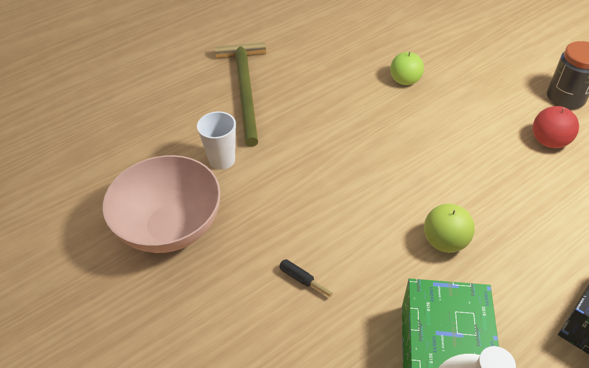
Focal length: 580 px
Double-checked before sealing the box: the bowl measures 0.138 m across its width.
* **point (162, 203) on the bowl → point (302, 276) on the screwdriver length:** 0.215 m
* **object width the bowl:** 0.138 m
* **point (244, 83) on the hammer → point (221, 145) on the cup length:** 0.17 m
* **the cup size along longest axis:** 0.077 m
